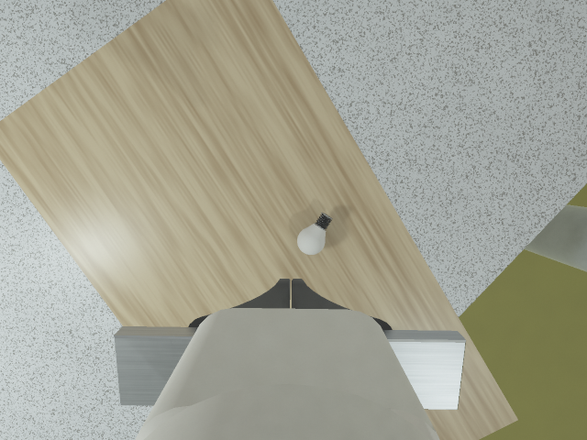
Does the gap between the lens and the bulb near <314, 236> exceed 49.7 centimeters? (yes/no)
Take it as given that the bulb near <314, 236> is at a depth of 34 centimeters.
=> No.
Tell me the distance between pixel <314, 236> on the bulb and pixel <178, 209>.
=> Approximately 15.5 centimeters.
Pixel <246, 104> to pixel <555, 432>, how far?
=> Approximately 222.2 centimeters.
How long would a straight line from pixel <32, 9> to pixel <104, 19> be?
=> Approximately 7.5 centimeters.
